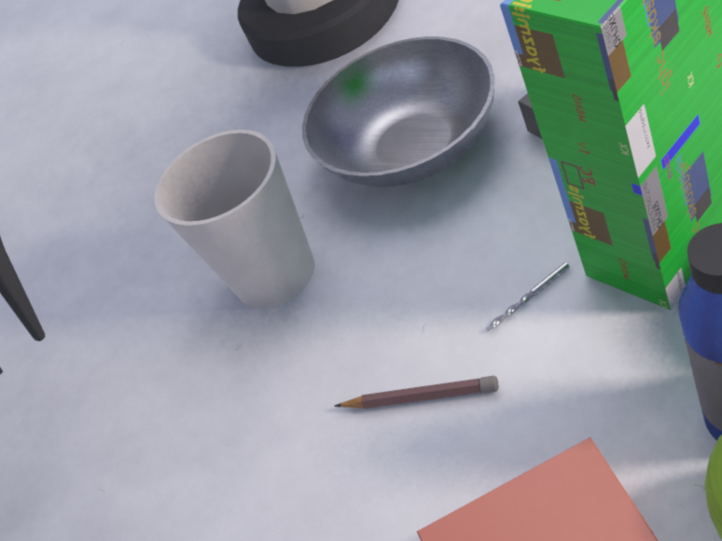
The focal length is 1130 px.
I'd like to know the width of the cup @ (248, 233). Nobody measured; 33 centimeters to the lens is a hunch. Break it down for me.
Depth: about 69.0 cm
Opposite edges: (202, 258), (285, 180)
Span in pixels = sqrt((285 - 202)^2 + (258 - 180)^2) = 114 px
Real span = depth * span in pixels / focal length = 69.0 * 114 / 1130 = 7.0 cm
